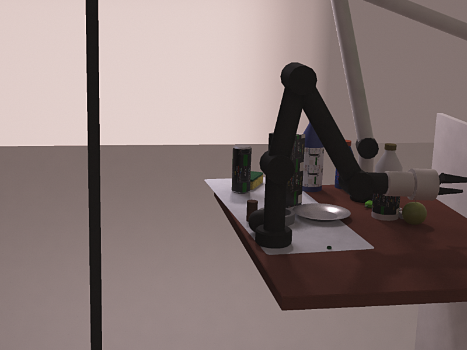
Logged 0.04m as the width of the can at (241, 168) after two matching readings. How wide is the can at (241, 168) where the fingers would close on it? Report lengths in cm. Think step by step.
Actual span ~ 4.0 cm, as given
So the width is 4.0 cm.
